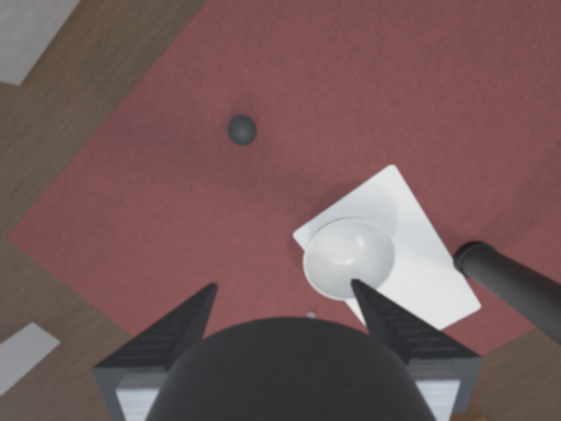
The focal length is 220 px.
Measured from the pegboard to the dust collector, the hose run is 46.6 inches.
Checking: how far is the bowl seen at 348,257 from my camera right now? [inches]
20.2 inches
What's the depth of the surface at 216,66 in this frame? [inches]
16.2 inches
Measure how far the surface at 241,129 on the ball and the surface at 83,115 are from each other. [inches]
49.8 inches
